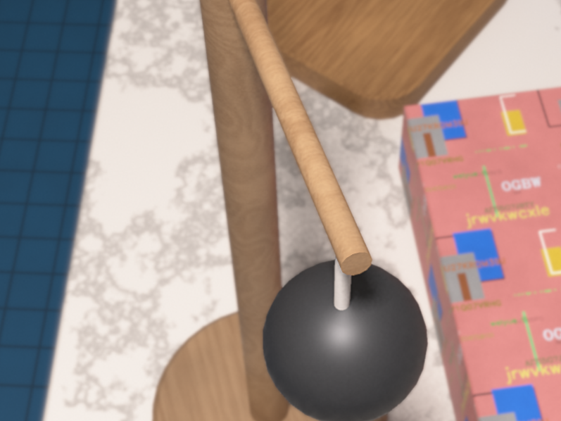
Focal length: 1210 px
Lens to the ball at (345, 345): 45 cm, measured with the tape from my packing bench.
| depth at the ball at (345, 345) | 45 cm |
